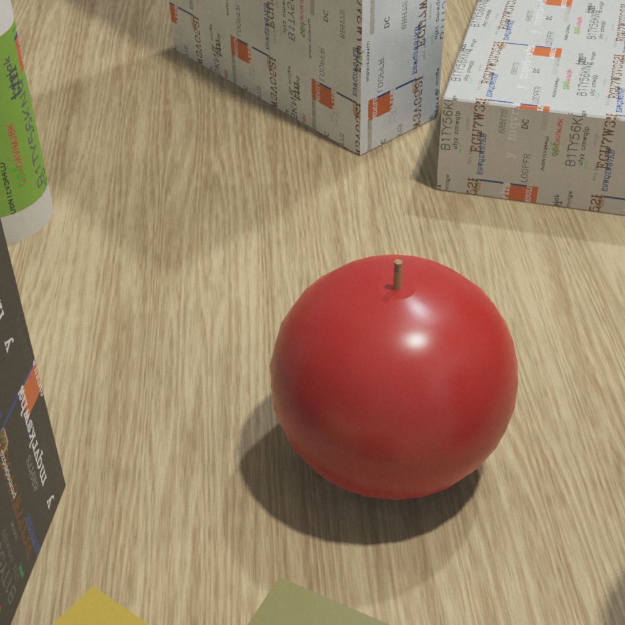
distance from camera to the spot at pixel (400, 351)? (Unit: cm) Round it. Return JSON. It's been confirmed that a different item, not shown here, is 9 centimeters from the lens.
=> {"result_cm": 33}
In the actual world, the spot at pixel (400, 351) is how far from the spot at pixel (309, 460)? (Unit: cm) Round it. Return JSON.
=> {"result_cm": 5}
